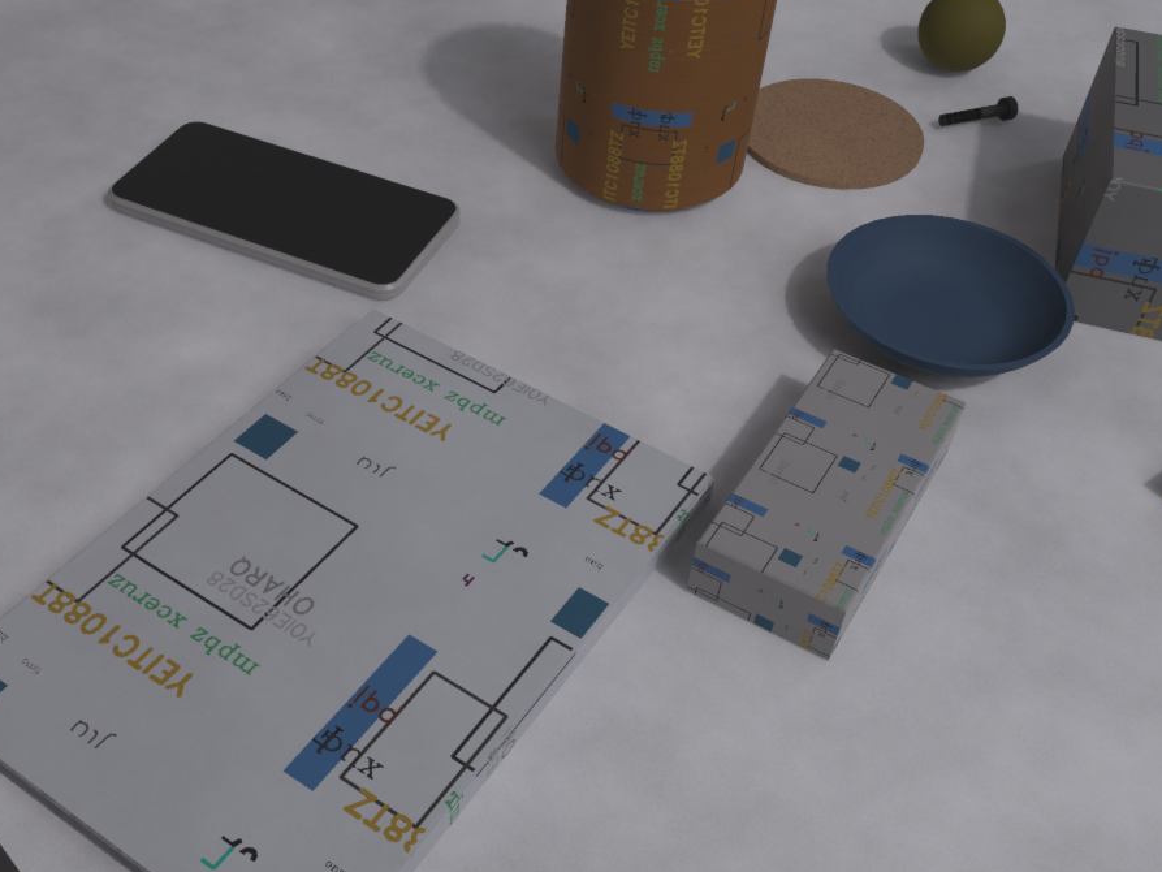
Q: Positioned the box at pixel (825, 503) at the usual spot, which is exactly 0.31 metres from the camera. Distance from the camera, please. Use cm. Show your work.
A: Depth = 31.0 cm (your figure)
No estimate is needed, so the answer is 31.0 cm.
